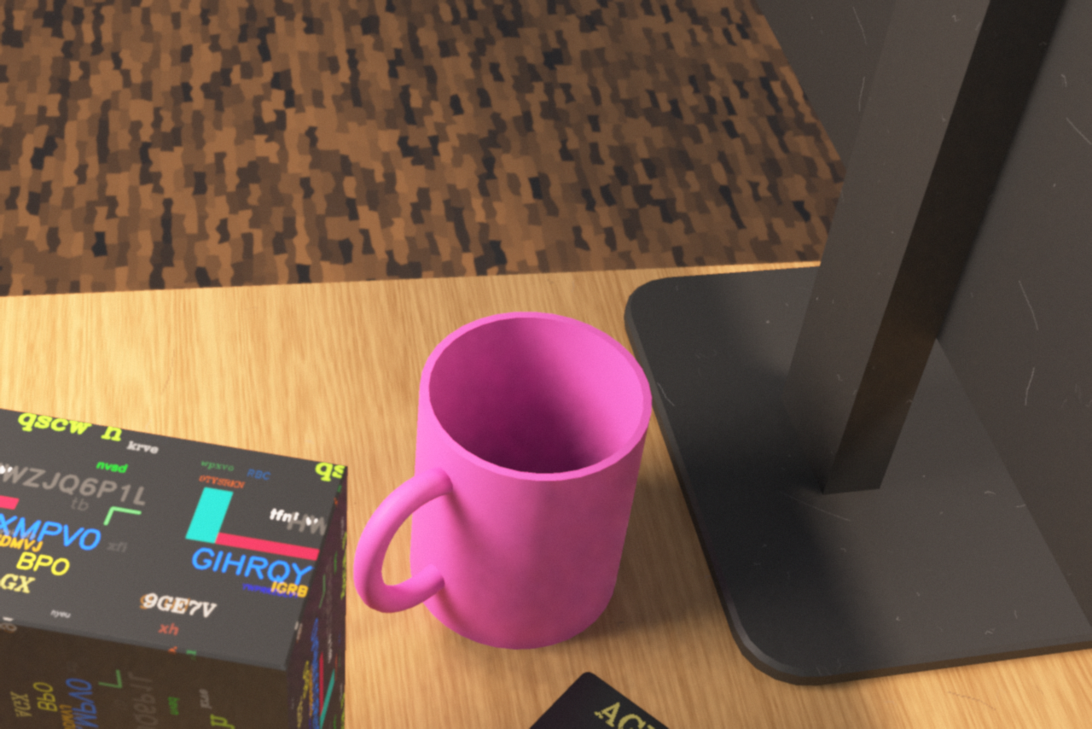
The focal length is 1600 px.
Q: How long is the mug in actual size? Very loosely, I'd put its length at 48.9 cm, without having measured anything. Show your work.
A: Distance from the camera ≈ 59.0 cm
Edge pixels: (464, 636), (564, 317)
Size in pixels = √((564 − 464)² + (636 − 317)²) = 334 px
True size = distance from the camera × size in pixels ÷ focal length = 59.0 × 334 ÷ 1600 = 12.3 cm
